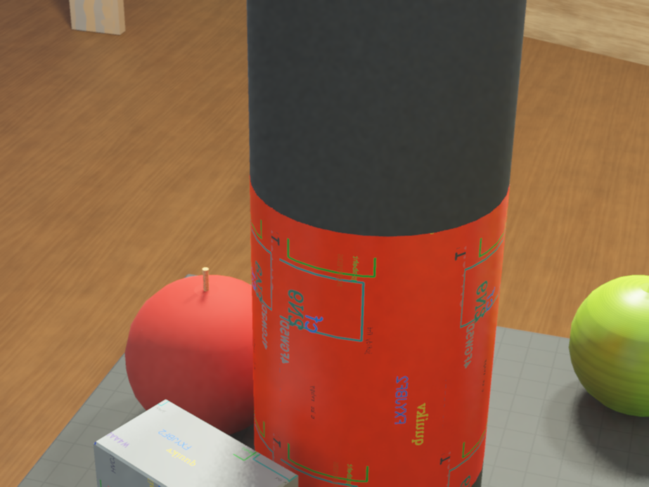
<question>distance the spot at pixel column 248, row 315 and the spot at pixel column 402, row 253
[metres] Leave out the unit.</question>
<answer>0.15</answer>
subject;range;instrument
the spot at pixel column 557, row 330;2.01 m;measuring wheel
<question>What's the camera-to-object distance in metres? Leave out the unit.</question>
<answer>2.01</answer>
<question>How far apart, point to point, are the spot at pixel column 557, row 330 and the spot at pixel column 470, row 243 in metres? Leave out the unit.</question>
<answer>1.65</answer>
